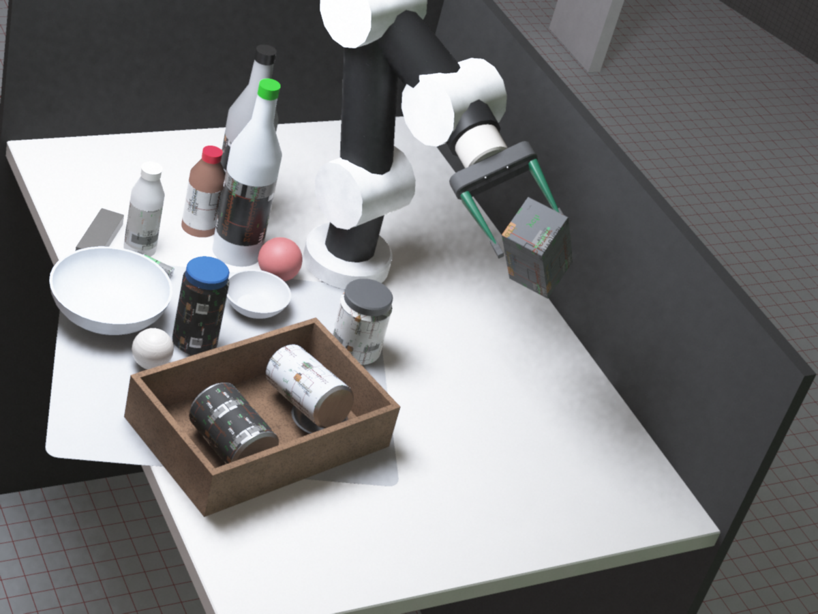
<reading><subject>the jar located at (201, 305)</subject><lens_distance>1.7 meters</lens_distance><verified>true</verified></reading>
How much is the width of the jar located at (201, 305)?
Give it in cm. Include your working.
Depth = 170.0 cm (given)
Edge pixels: (179, 301), (224, 310)
Apparent size = √((224 - 179)² + (310 - 301)²) = 46 px
Focal length ≈ 1640 px
True size = depth · apparent size / focal length = 170.0 · 46 / 1640 = 4.8 cm
